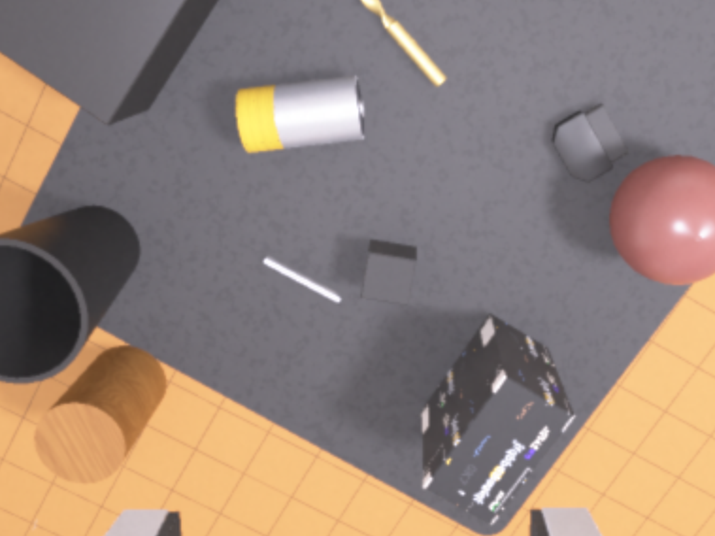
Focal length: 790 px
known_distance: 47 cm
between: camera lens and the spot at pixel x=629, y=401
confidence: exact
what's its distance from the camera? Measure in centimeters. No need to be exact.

47

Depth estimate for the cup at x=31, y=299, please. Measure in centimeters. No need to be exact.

43

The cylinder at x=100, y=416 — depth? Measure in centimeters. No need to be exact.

41

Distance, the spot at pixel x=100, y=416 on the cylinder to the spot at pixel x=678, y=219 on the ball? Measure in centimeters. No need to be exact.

30

